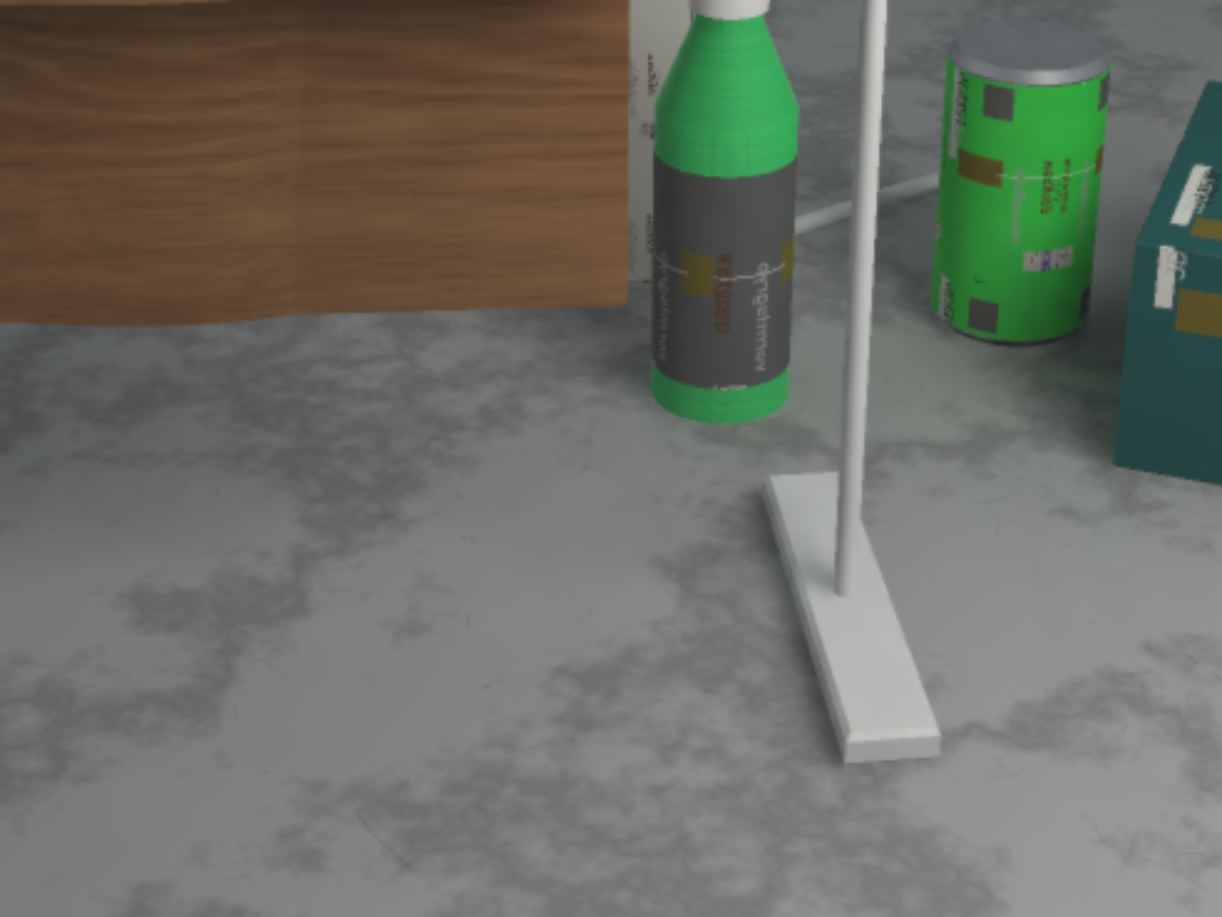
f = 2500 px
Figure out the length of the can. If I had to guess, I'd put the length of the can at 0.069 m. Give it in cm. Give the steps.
Depth ≈ 102.6 cm
Opposite edges: (1008, 343), (1031, 21)
Apparent size = √((1031 − 1008)² + (343 − 21)²) = 323 px
Actual size = depth × apparent size / focal length = 102.6 × 323 / 2500 = 13.3 cm
